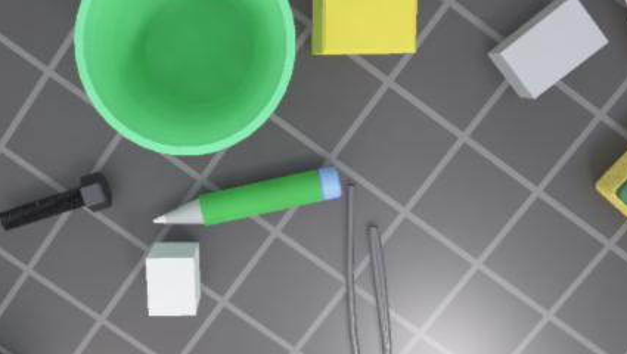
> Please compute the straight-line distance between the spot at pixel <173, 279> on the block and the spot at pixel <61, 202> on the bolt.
65 mm
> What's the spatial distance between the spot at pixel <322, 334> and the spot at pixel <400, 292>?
43 mm
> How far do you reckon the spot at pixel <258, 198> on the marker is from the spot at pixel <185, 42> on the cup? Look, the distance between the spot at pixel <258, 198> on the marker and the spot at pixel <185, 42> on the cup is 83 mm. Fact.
83 mm
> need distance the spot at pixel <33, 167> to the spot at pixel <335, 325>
175 mm
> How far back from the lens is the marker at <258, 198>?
342 mm
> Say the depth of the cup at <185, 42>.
339 mm
